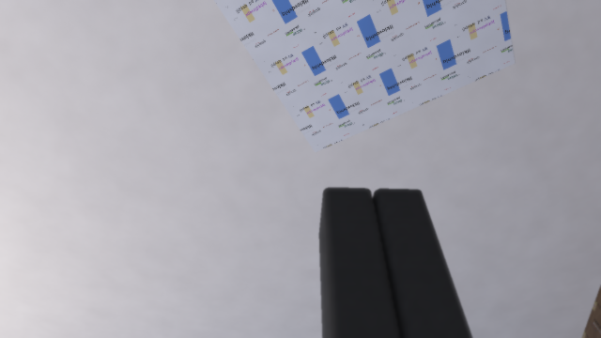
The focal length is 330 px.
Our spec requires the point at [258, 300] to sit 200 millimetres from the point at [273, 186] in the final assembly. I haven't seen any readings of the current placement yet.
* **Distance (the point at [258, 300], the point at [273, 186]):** 271 millimetres
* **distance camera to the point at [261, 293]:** 563 millimetres
